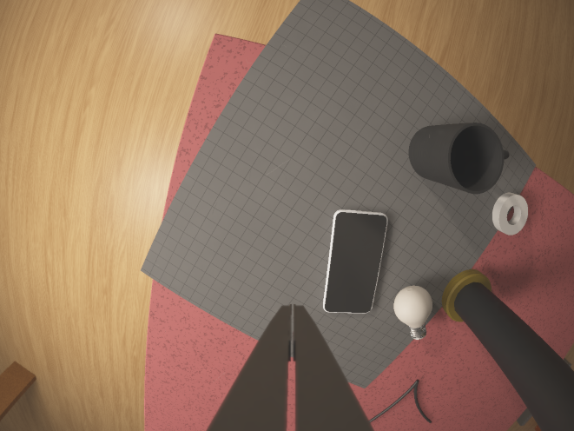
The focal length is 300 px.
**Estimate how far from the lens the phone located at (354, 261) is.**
Looks like 407 mm.

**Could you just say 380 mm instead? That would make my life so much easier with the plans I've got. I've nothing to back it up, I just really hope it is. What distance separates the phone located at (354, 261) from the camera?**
Estimated at 407 mm.

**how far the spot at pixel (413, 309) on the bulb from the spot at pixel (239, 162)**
roughly 309 mm

